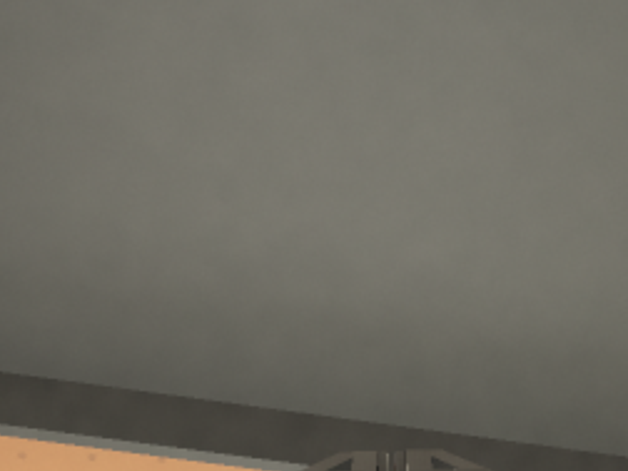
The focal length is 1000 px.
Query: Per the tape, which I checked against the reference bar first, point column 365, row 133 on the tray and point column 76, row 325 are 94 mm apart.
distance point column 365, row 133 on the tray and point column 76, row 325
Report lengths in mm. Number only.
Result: 94
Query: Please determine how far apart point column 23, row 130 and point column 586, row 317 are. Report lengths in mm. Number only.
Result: 153
